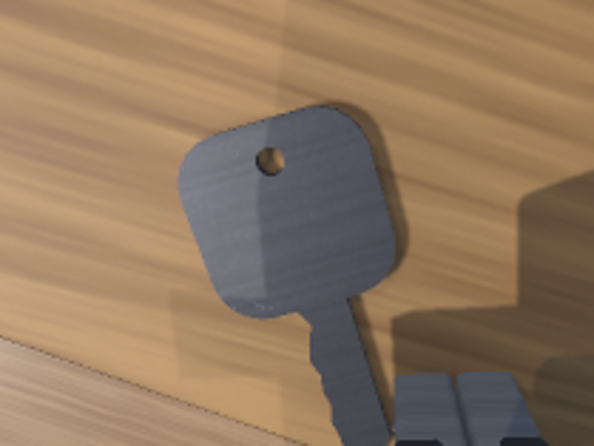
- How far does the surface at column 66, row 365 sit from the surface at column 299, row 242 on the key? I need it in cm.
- 4.3 cm
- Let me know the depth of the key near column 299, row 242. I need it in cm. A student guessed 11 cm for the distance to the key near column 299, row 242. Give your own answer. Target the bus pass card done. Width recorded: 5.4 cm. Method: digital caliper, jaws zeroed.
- 10.5 cm
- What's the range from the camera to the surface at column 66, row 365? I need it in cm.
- 11.5 cm
